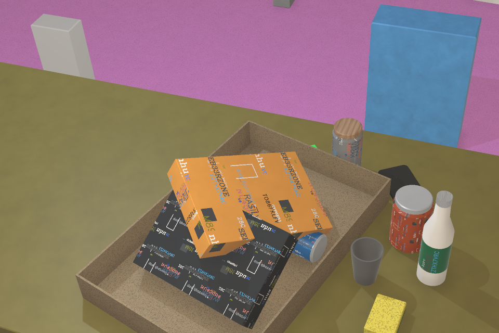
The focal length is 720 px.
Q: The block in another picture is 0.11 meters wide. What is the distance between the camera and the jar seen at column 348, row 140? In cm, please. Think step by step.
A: True span ≈ 6.9 cm
Edge pixels: (332, 140), (362, 142)
Span in the image = √((362 - 332)² + (142 - 140)²) = 30 px
Depth = focal length · true span / span in the image = 720 · 6.9 / 30 = 165.6 cm
